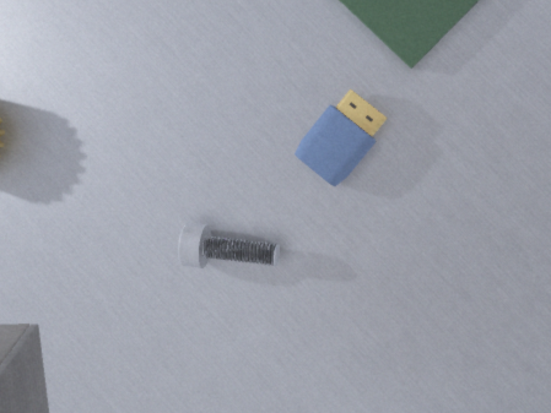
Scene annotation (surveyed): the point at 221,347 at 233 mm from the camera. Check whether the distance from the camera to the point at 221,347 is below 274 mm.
yes

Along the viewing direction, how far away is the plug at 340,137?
approximately 209 mm

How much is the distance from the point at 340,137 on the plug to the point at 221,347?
approximately 81 mm

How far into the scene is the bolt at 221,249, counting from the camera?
approximately 220 mm

